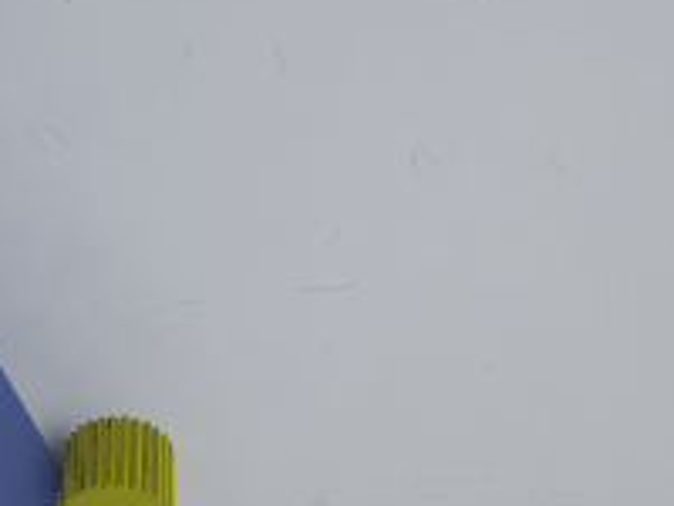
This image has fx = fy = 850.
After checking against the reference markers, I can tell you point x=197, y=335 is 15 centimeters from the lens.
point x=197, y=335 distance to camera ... 15 centimeters
